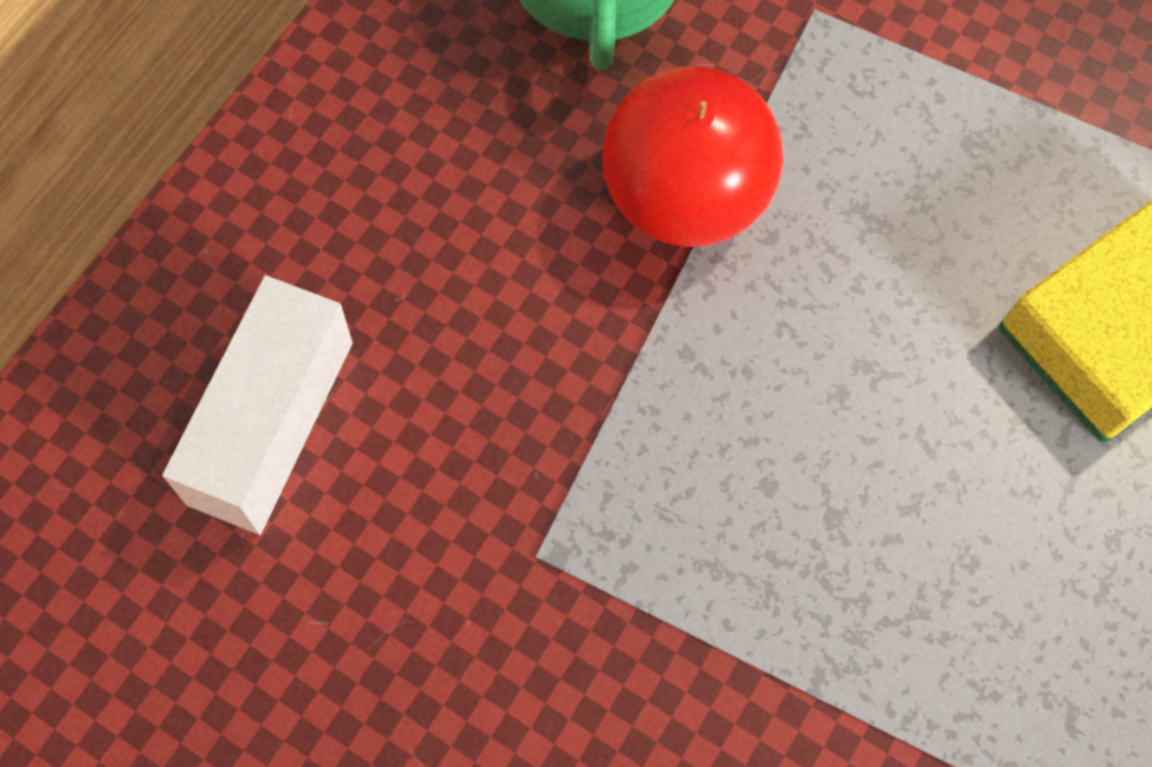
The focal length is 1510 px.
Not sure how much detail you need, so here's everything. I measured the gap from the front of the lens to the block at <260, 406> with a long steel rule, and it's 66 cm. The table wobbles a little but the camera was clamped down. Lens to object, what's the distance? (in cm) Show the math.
Distance = 66.0 cm (your figure)
No estimate is needed, so the answer is 66.0 cm.
